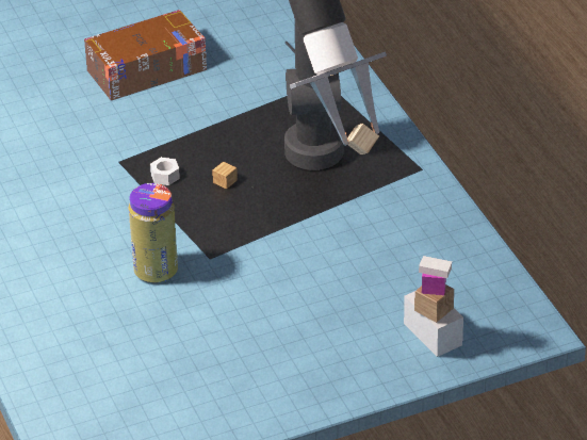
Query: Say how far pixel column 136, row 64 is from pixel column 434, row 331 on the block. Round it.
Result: 75 cm
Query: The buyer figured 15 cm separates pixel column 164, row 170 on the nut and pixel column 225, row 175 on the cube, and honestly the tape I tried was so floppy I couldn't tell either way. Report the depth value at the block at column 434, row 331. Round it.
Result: 309 cm
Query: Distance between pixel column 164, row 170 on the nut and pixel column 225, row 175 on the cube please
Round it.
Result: 11 cm
